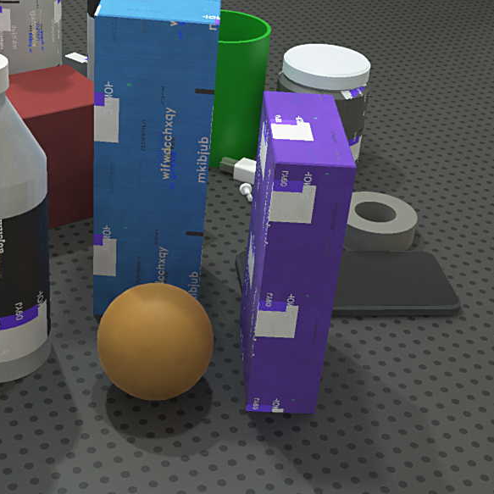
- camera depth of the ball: 49.7 cm.
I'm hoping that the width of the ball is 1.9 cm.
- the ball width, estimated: 6.5 cm.
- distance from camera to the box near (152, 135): 53.4 cm.
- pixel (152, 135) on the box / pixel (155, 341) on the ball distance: 12.1 cm.
